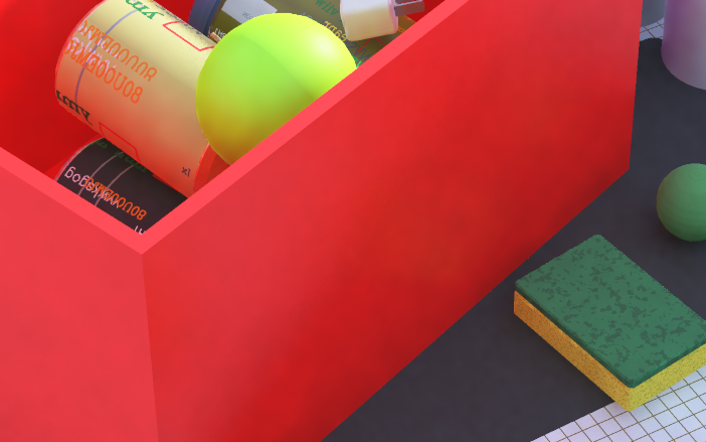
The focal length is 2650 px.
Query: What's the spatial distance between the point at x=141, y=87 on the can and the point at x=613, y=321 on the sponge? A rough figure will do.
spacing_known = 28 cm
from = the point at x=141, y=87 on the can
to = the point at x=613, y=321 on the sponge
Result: 28 cm
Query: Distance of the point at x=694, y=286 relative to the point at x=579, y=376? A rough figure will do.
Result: about 9 cm
